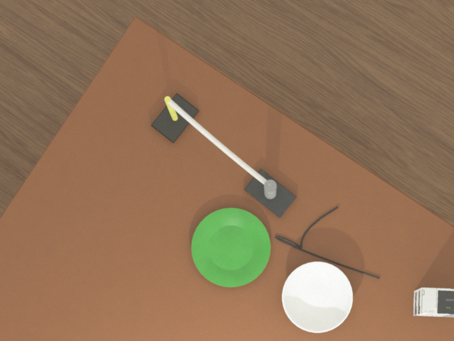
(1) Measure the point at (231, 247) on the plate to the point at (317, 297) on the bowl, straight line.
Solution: approx. 0.8 ft
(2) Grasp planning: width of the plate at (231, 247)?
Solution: approx. 0.6 ft
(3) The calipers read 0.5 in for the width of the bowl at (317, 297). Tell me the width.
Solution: Roughly 0.5 ft. The 0.5 in figure must have the wrong number or unit.
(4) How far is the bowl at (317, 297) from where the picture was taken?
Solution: approx. 17.4 ft
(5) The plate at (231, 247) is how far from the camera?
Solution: approx. 17.4 ft
